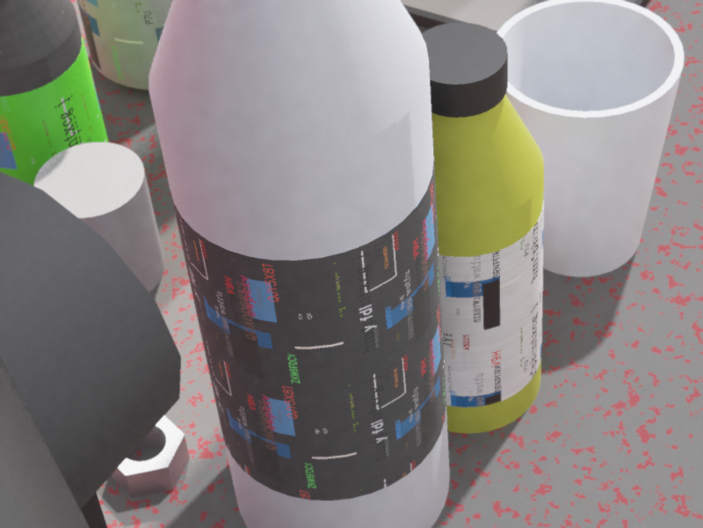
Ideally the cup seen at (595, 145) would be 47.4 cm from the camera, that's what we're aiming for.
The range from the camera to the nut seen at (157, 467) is 55.4 cm.
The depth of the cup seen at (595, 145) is 56.1 cm.
